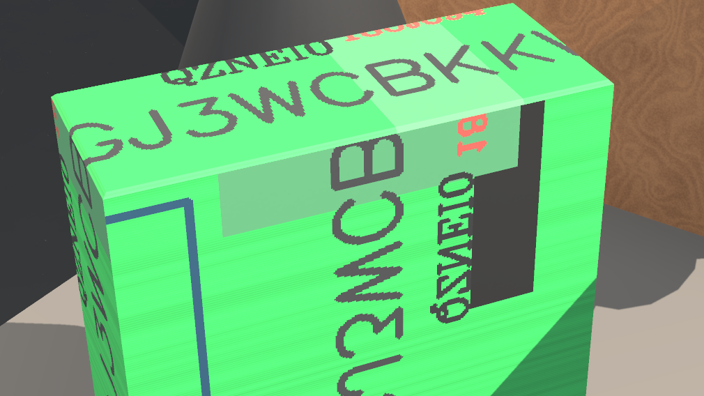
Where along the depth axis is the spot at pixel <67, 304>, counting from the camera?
493 millimetres.
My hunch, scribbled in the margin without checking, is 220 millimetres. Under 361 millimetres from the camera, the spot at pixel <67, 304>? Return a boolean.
False
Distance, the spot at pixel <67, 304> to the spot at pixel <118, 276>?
275 millimetres.
